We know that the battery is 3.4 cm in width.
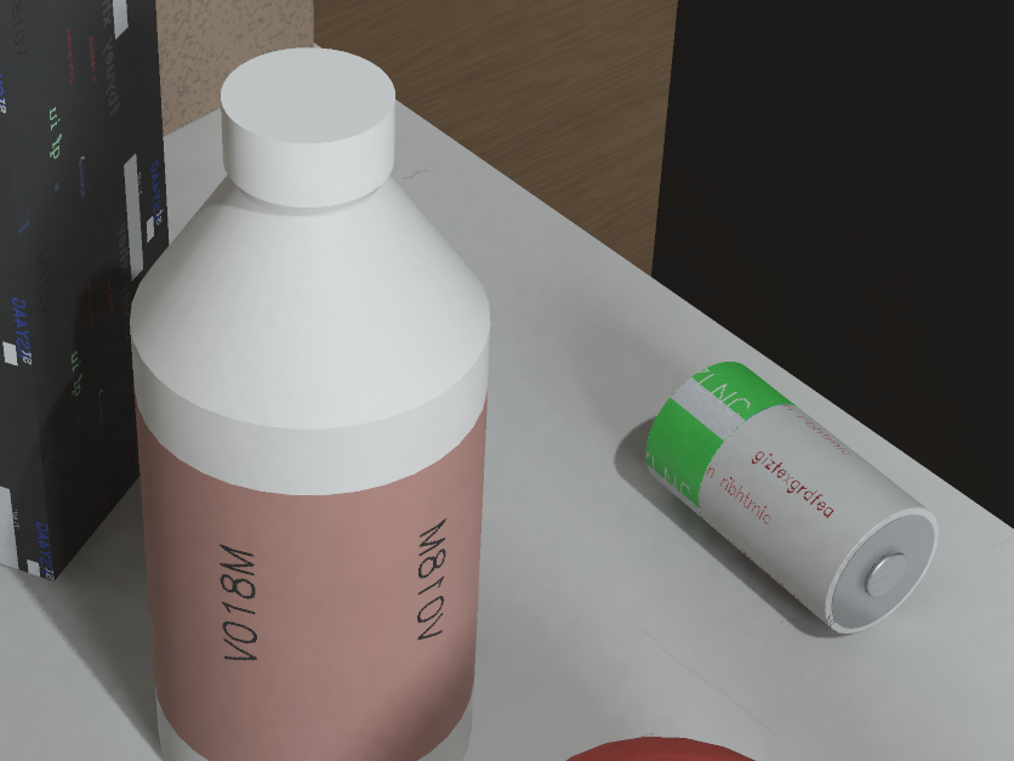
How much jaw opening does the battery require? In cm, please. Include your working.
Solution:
Physical span ≈ 3.4 cm (your figure)
So the width is 3.4 cm.
